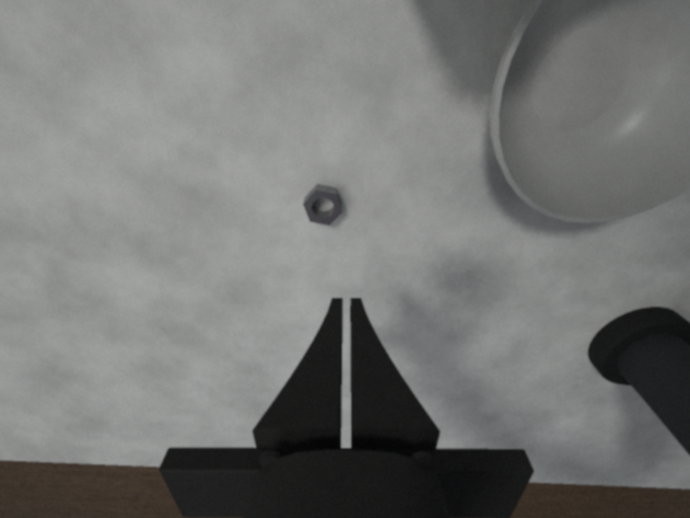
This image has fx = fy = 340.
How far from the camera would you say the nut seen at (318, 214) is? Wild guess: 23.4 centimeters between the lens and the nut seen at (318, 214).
26.1 centimeters
